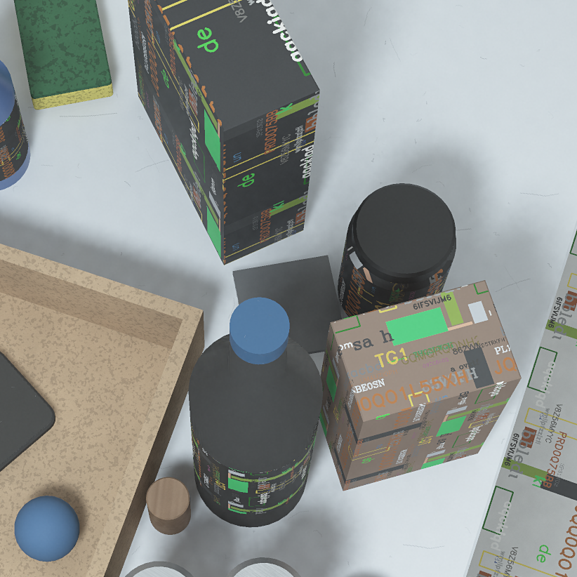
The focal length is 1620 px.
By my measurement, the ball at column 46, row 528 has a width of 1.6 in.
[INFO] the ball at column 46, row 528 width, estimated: 1.6 in.
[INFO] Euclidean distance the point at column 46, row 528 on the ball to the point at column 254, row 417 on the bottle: 8.3 in.
